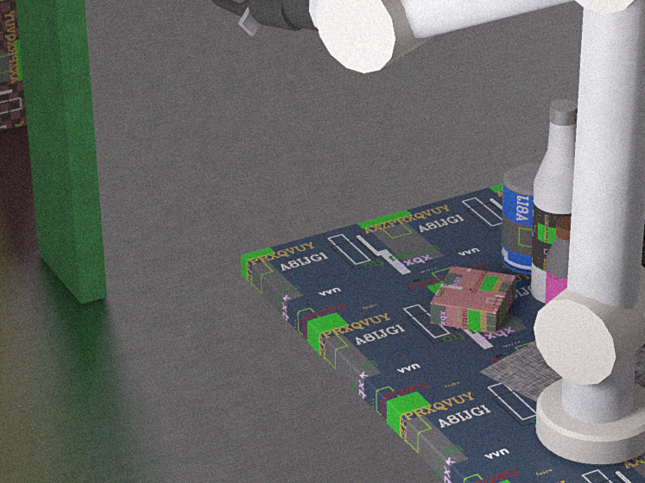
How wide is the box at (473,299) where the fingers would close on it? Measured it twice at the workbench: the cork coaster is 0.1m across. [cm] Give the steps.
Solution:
Depth ~ 256.1 cm
Endpoints: (436, 293), (509, 305)
Apparent size = sqrt((509 - 436)**2 + (305 - 293)**2) = 74 px
Focal length ~ 2350 px
Actual size = depth * apparent size / focal length = 256.1 * 74 / 2350 = 8.1 cm
